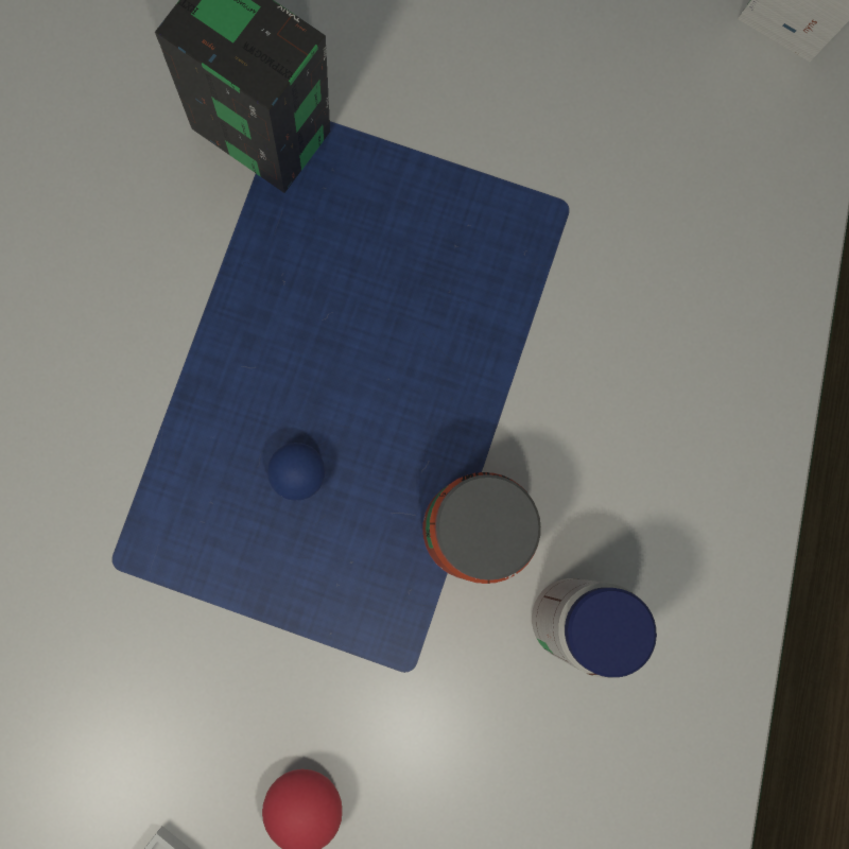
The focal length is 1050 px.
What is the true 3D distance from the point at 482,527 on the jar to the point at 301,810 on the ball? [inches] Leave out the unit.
9
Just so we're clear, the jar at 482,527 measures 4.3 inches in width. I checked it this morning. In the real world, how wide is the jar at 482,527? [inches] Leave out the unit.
4.3
